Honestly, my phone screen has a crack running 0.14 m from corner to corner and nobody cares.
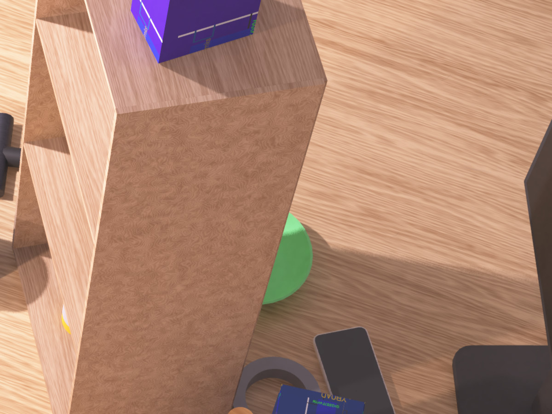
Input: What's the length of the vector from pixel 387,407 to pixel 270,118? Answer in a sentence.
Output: The Euclidean distance from pixel 387,407 to pixel 270,118 measures 0.72 m.
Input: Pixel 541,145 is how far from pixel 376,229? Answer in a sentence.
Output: From pixel 376,229 to pixel 541,145 it is 0.28 m.
